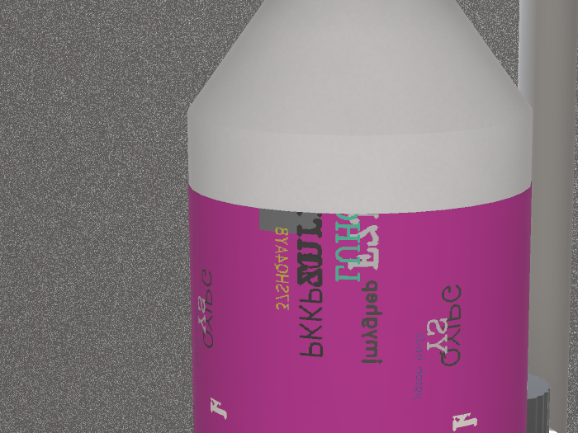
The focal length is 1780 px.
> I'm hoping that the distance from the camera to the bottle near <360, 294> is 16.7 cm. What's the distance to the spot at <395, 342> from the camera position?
Estimated at 32 cm.
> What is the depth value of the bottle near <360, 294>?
Looks like 31.8 cm.
